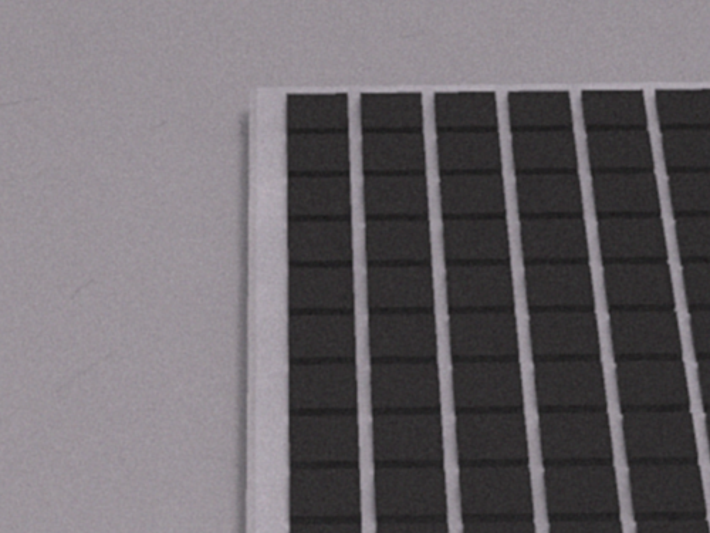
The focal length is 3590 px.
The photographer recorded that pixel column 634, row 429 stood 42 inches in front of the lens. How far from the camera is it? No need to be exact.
42 inches

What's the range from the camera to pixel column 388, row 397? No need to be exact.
around 42 inches

